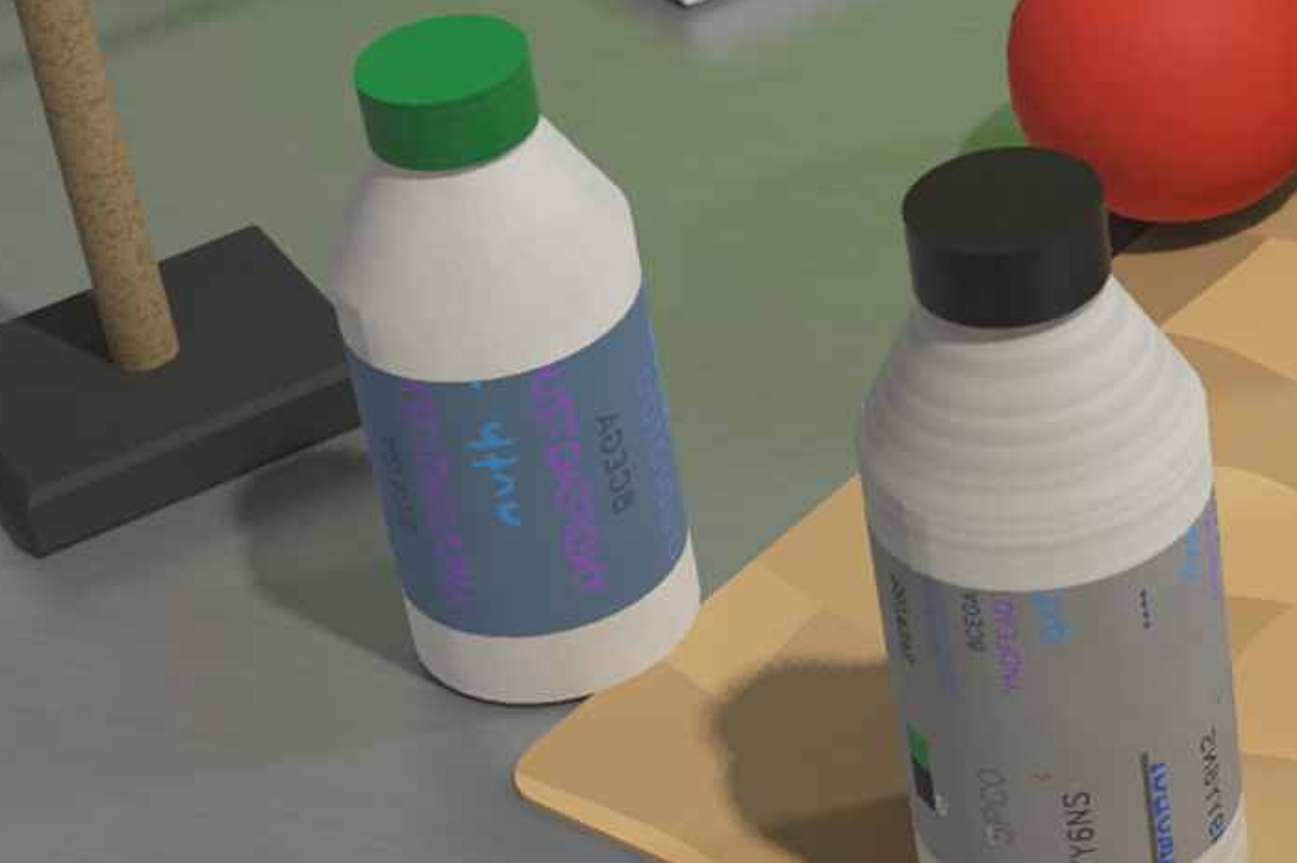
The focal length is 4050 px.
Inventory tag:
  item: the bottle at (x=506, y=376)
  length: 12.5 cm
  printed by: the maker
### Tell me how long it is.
12.5 cm

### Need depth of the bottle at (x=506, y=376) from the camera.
Around 68.9 cm

